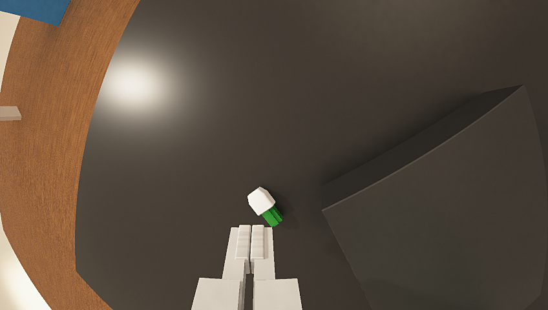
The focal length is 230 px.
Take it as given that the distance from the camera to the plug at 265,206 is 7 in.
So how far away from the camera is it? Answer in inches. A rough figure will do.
7 in
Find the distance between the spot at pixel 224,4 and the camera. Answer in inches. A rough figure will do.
7 in
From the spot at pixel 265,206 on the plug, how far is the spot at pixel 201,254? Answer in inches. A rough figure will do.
4 in
